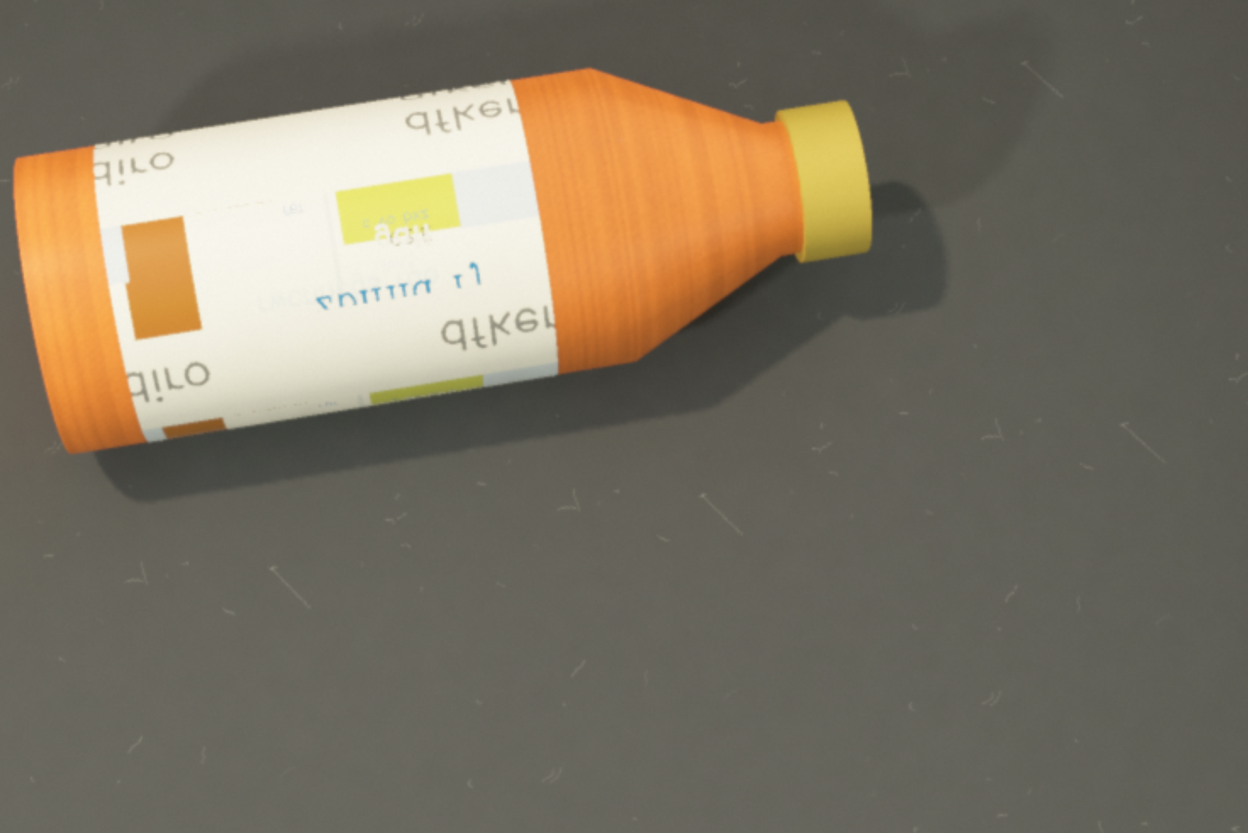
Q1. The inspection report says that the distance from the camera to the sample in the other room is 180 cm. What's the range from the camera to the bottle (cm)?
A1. 56.4

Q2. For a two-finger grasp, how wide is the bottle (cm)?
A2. 5.6

